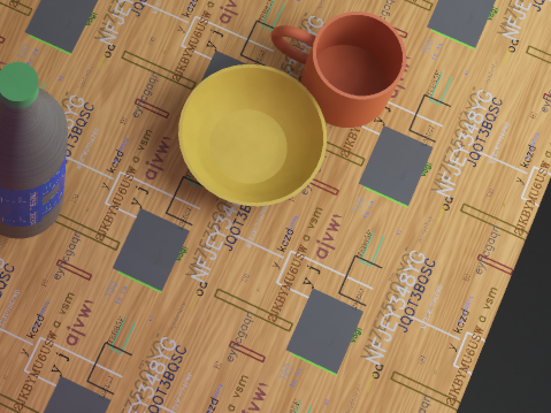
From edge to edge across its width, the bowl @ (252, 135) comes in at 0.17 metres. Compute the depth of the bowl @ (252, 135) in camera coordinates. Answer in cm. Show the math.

Physical size = 17.0 cm (your figure)
Edge pixels: (178, 135), (326, 135)
Size in pixels = 326 - 178 = 148 px
Focal length: about 1990 px
Depth = focal length * physical size / size in pixels = 1990 * 17.0 / 148 = 228.6 cm
